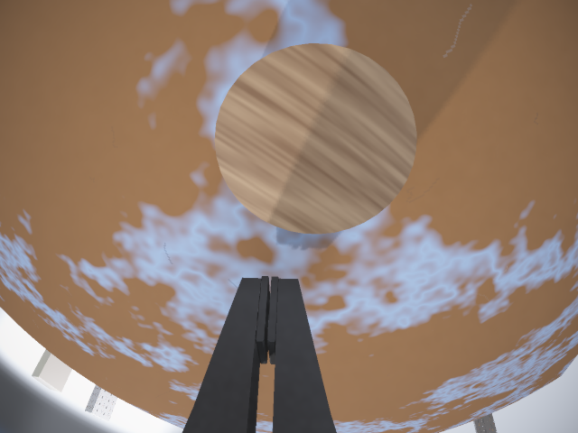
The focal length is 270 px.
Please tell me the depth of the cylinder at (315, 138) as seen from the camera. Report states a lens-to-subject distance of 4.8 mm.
Roughly 4.8 centimetres. The 4.8 mm figure must have the wrong number or unit.

